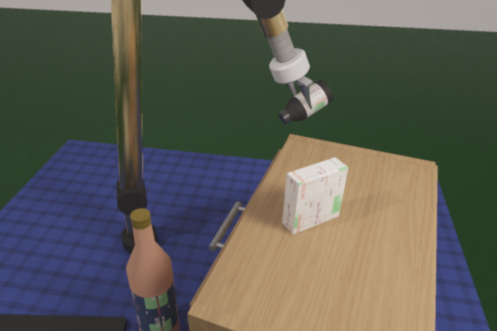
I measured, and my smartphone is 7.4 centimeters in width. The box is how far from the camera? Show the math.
Real size ≈ 8.4 cm
Endpoints: (284, 205), (344, 185)
Size in pixels = sqrt((344 - 284)^2 + (205 - 185)^2) = 63 px
Focal length ≈ 420 px
Depth = focal length * real size / size in pixels = 420 * 8.4 / 63 = 56.0 cm
